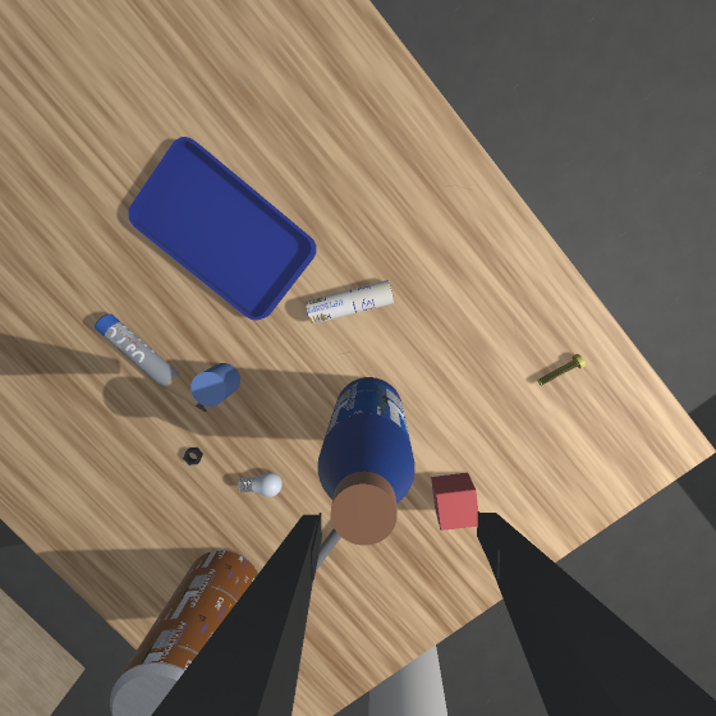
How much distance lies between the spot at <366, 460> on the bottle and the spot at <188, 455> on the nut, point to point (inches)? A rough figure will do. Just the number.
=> 8
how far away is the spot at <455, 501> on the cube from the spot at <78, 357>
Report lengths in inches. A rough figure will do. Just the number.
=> 13
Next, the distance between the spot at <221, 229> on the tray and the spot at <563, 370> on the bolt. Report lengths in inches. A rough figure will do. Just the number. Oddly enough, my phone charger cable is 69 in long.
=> 11
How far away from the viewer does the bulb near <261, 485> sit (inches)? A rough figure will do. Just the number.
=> 14
